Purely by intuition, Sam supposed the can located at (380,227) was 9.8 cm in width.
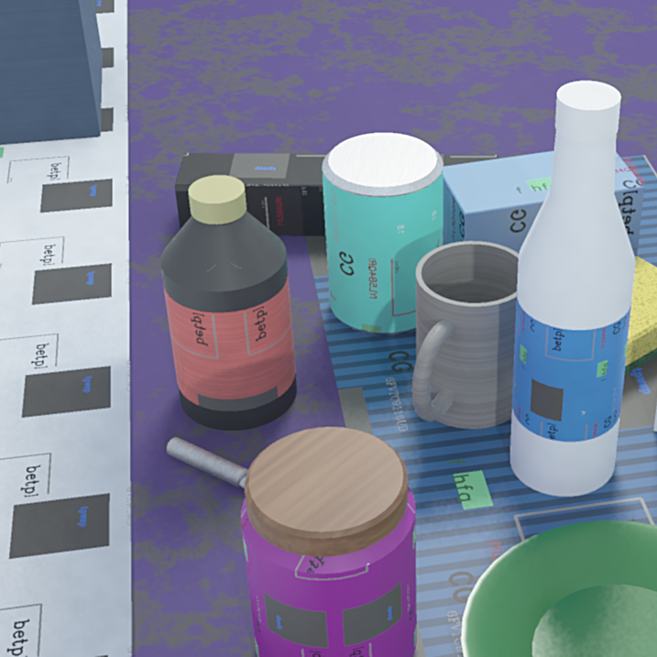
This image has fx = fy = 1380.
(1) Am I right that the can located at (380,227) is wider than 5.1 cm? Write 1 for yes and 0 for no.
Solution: 1
